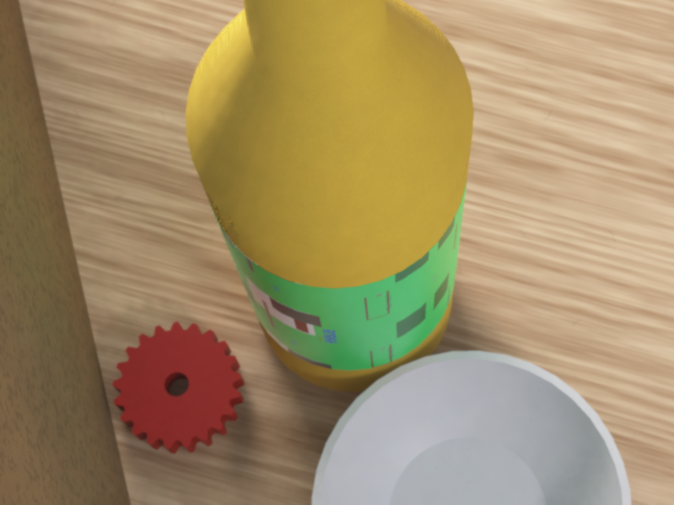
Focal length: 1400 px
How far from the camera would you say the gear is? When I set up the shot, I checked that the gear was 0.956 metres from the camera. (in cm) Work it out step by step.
Distance from the camera = 95.6 cm (given)
Answer: 95.6 cm
